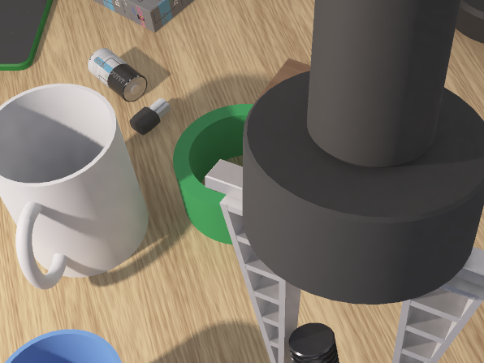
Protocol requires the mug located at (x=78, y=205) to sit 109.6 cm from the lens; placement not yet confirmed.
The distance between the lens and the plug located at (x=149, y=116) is 69.6 cm.
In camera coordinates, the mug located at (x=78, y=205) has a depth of 55.4 cm.
